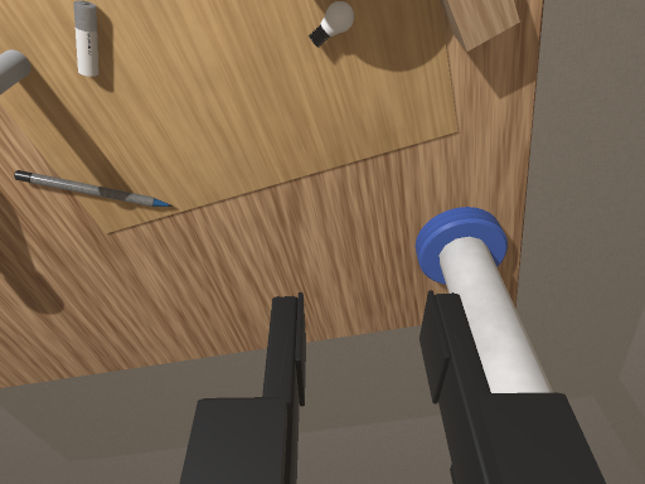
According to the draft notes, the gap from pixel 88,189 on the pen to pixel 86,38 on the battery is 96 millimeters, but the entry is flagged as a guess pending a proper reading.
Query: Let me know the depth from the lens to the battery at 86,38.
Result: That's 331 millimeters.
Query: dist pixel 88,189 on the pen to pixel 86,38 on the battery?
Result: 140 millimeters or so.
